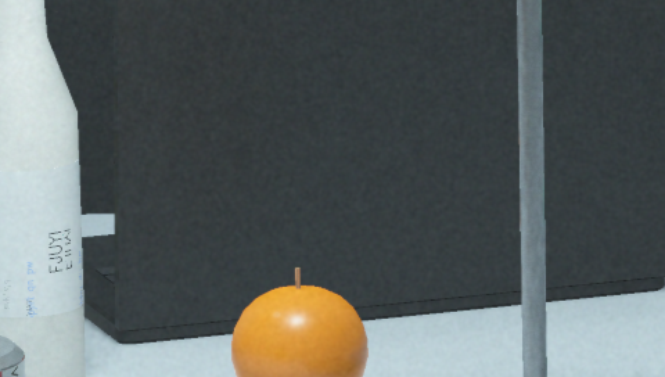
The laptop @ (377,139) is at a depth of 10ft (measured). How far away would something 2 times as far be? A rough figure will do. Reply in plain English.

Going by the figure you gave, it's 20ft.

